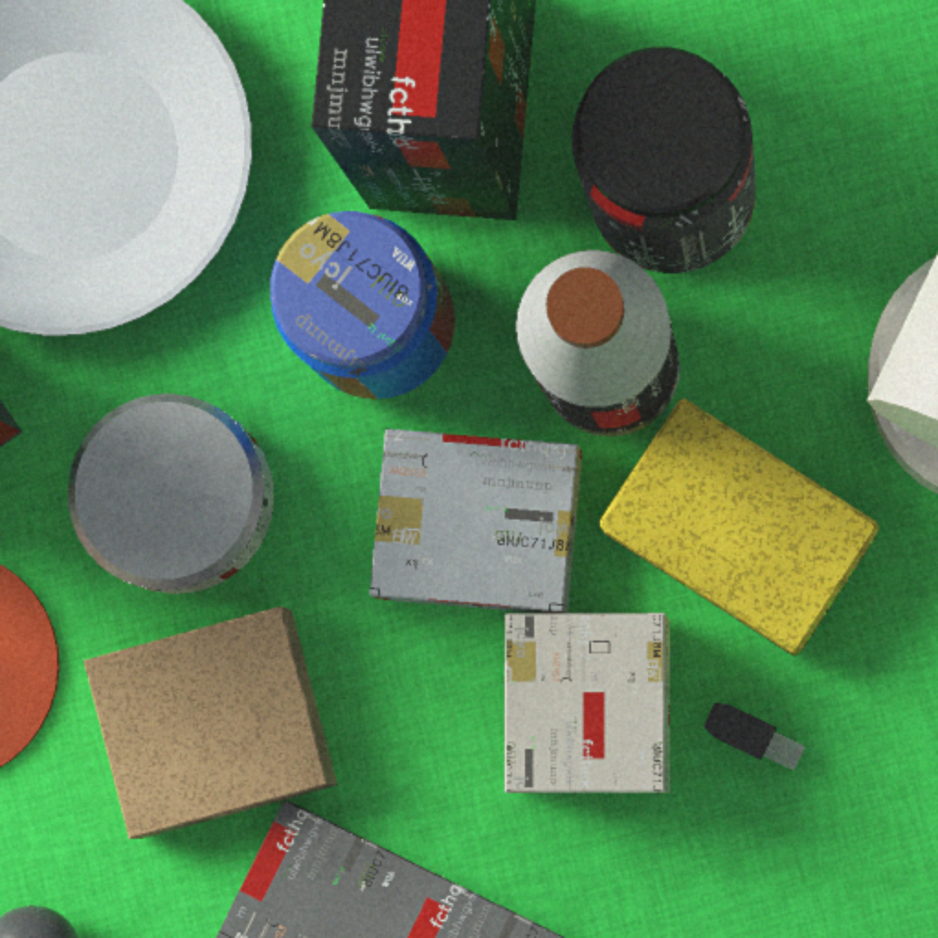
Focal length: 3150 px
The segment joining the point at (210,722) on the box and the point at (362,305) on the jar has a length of 0.6 feet.
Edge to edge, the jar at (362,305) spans 0.2 feet.
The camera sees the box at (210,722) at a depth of 4.4 feet.
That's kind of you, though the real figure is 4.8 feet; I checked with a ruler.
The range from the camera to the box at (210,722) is 4.8 feet.
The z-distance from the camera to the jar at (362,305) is 4.6 feet.
